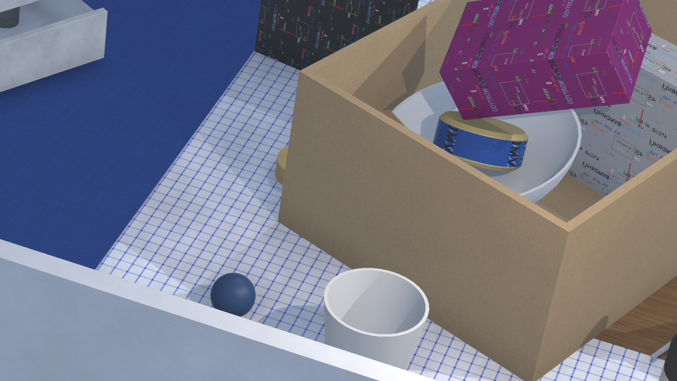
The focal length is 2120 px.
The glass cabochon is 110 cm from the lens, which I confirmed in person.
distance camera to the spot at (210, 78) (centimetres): 330
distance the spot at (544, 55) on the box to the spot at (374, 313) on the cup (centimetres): 28
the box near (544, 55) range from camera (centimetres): 187
